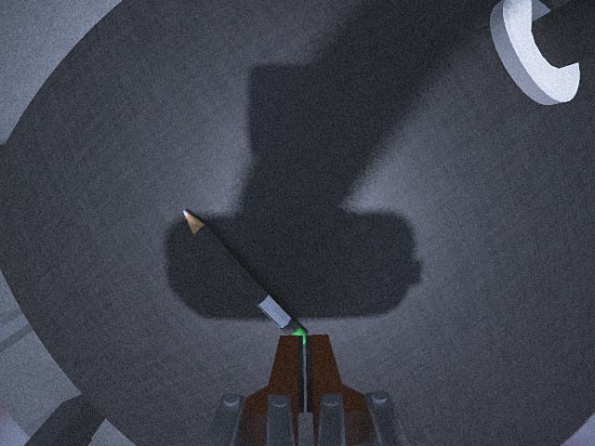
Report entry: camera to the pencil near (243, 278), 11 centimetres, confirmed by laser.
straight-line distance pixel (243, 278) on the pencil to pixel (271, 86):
8 centimetres.
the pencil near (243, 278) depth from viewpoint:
11 centimetres.
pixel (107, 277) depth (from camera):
12 centimetres.
